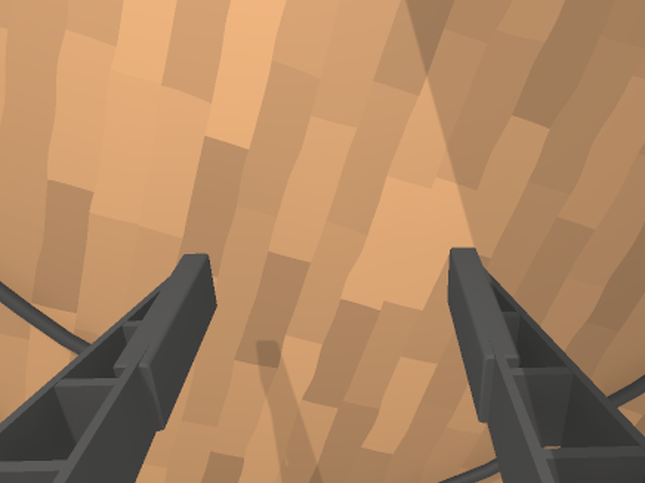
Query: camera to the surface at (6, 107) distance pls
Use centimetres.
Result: about 15.1 centimeters
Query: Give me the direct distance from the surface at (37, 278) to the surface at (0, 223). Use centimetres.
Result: about 2.1 centimeters
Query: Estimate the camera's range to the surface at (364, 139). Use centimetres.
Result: about 14.8 centimeters
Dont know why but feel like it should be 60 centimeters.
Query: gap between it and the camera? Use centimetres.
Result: about 14.8 centimeters
